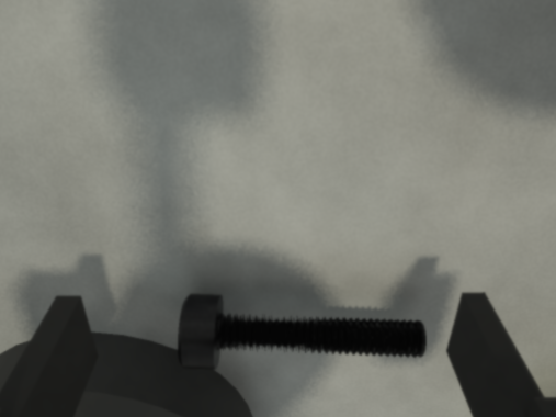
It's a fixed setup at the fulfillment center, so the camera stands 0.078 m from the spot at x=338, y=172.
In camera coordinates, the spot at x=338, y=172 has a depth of 0.078 m.
